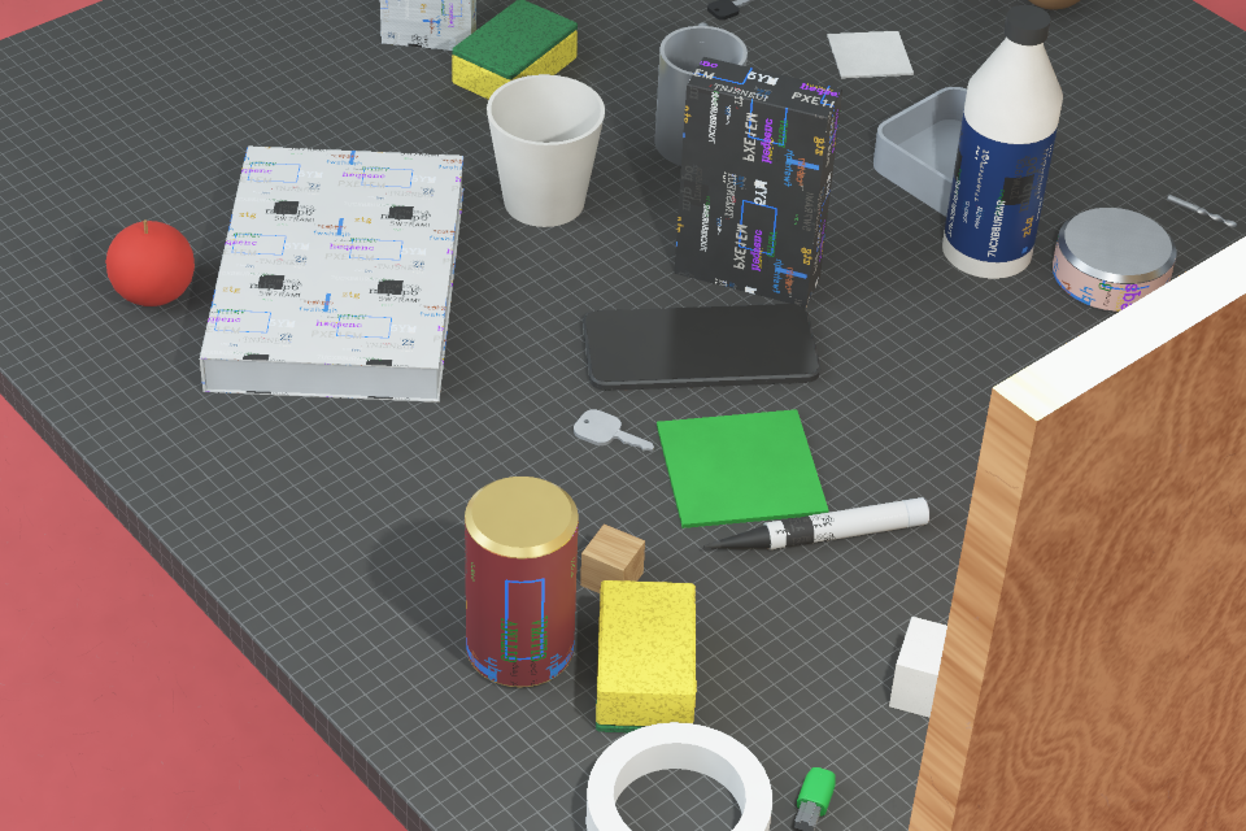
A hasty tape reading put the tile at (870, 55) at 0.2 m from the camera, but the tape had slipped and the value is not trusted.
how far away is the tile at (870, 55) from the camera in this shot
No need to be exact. 2 m
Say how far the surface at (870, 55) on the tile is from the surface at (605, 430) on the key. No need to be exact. 0.5 m
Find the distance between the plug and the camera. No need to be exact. 1.4 m
